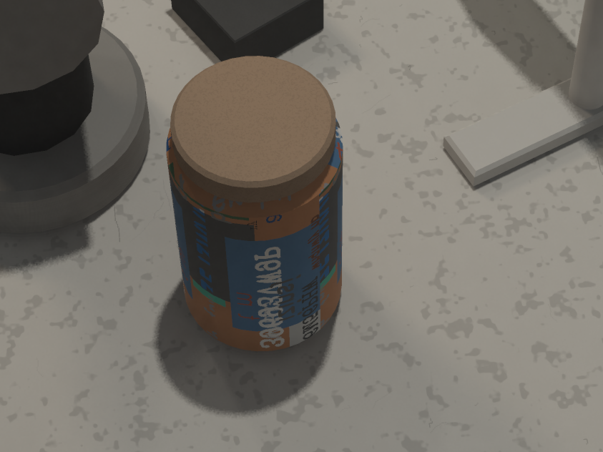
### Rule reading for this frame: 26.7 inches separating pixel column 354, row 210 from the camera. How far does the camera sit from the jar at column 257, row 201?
22.3 inches.

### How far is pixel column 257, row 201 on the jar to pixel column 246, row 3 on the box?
6.4 inches.

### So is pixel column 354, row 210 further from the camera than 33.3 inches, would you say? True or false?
False.

